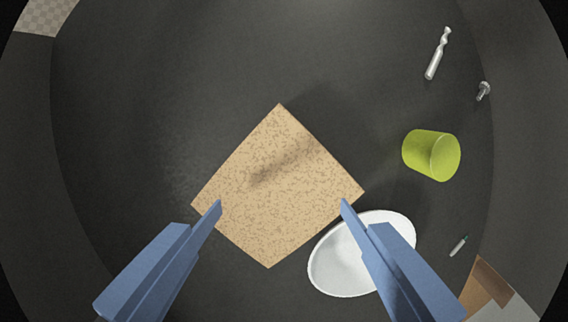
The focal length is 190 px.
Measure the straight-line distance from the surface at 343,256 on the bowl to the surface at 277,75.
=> The vector from the surface at 343,256 on the bowl to the surface at 277,75 has a length of 22.5cm.
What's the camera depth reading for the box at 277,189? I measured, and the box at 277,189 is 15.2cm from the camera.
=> Seen from the camera, the box at 277,189 lies at a depth of 15.2cm.
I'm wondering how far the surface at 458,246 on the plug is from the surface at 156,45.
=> The distance from the surface at 458,246 on the plug to the surface at 156,45 is 53.3cm.
